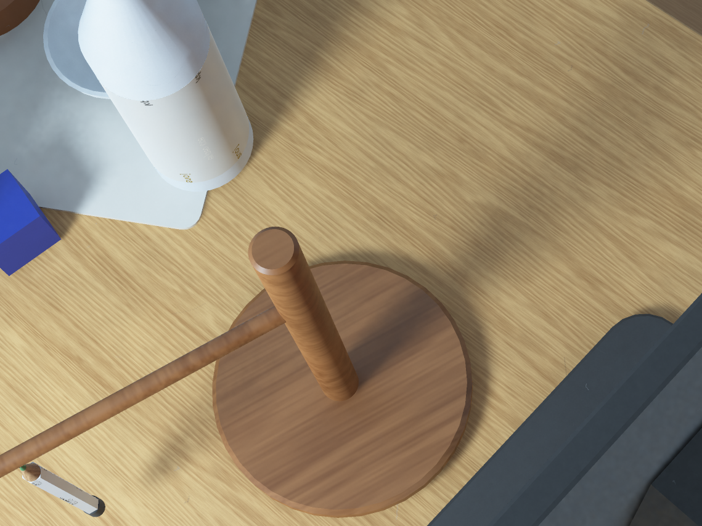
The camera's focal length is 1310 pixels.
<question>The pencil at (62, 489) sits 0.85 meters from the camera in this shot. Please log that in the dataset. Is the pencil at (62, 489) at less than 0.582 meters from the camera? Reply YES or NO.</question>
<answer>NO</answer>
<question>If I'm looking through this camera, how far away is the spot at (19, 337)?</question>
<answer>approx. 1.033 meters</answer>
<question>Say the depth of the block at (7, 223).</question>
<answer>approx. 1.008 meters</answer>
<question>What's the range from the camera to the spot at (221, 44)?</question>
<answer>approx. 1.098 meters</answer>
